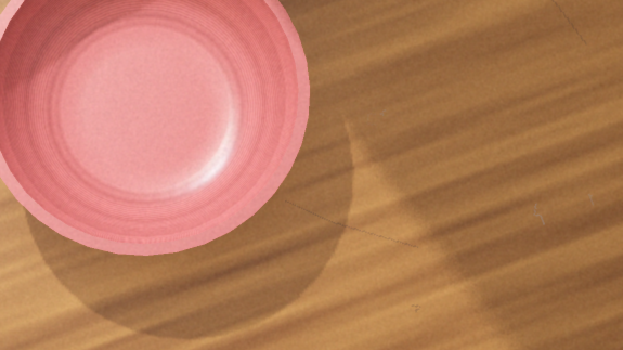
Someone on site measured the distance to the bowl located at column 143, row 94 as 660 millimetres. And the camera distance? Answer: 660 millimetres
